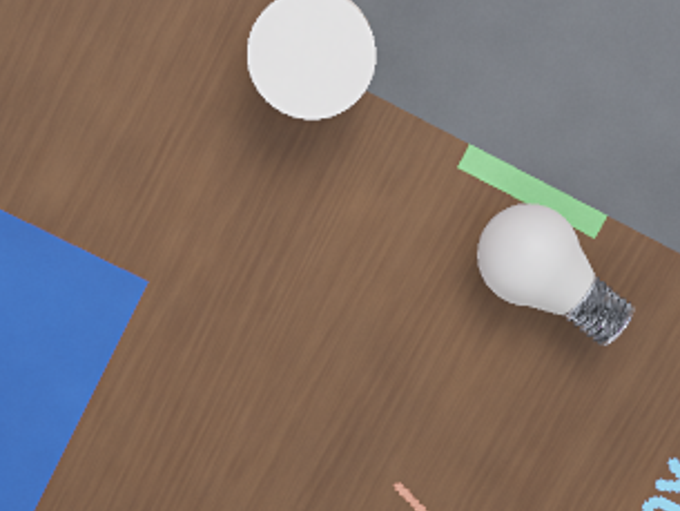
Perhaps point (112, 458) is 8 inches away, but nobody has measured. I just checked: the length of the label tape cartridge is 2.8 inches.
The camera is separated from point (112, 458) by 14.4 inches.
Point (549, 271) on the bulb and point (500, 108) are 1.8 inches apart.
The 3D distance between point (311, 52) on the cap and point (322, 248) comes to 2.4 inches.
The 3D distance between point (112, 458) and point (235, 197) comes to 3.1 inches.
